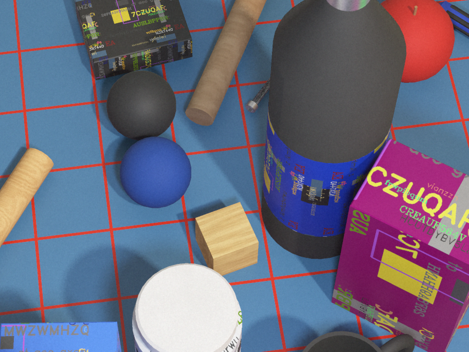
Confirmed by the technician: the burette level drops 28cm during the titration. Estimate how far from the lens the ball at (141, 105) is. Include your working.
Actual size: about 5.6 cm
Opposite edges: (107, 112), (174, 97)
Apparent size = sqrt((174 - 107)^2 + (112 - 97)^2) = 69 px
Focal length: about 1410 px
Depth = focal length * actual size / apparent size = 1410 * 5.6 / 69 = 114.4 cm
